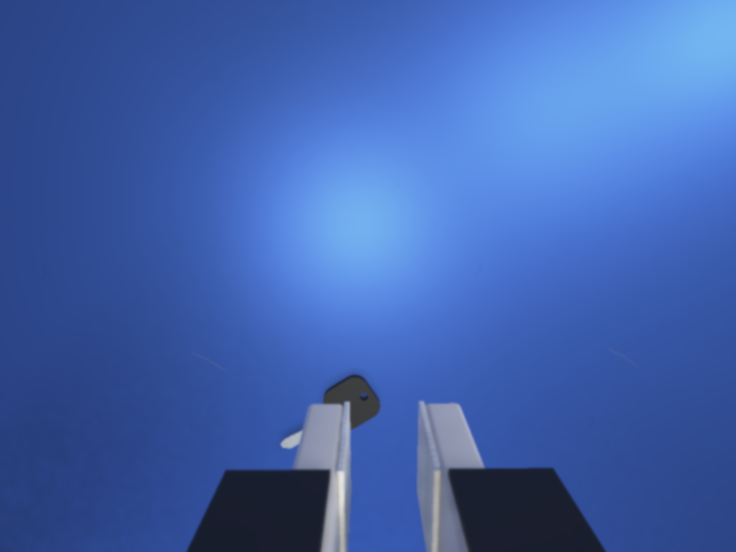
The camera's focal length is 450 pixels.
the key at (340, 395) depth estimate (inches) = 8.6
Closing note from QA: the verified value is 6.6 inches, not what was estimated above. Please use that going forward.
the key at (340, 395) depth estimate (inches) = 6.6
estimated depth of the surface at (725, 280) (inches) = 6.4
